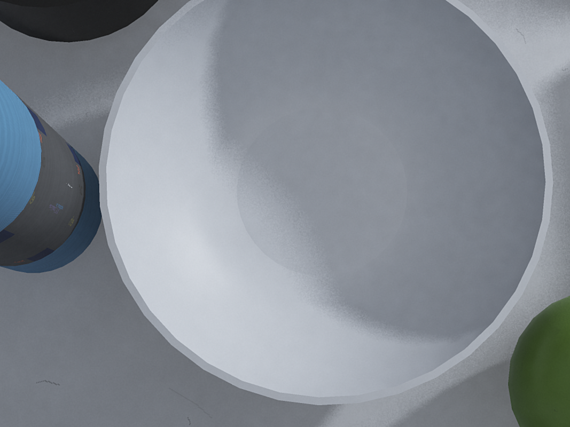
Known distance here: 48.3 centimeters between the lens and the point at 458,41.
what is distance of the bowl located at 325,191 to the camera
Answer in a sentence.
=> The depth is 50.8 centimeters.
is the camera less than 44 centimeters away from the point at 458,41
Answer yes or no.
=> no
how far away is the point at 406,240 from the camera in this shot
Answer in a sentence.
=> That's 50.4 centimeters.
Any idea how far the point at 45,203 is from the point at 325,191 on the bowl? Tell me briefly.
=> Straight line: 15.5 centimeters.
